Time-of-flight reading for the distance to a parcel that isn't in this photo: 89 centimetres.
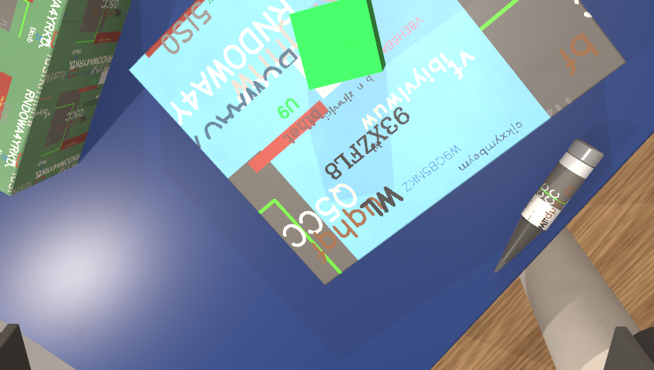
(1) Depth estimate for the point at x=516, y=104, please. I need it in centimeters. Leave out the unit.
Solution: 29.8
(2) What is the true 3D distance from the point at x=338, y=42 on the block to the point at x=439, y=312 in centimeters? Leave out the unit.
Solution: 20.6
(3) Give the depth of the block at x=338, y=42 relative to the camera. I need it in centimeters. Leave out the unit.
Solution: 26.6
